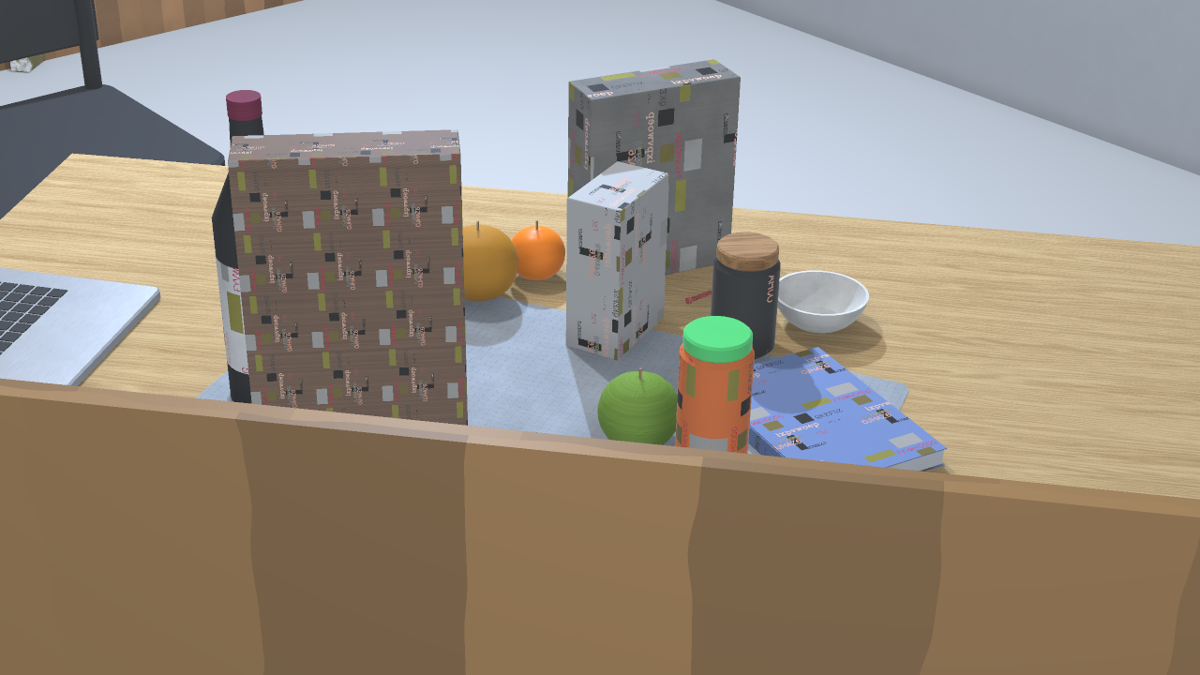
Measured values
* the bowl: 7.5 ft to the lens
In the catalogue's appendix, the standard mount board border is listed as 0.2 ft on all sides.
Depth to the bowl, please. 7.5 ft from the camera.
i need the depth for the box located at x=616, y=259 Depth: 6.9 ft.
